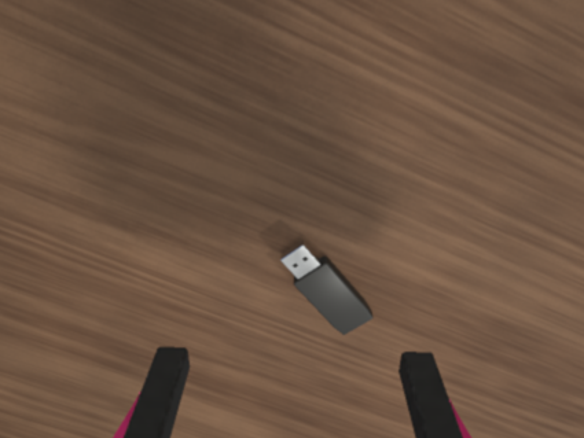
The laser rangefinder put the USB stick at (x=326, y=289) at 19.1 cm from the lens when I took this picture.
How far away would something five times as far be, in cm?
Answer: 95.5 cm
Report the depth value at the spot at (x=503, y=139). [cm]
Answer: About 16.9 cm
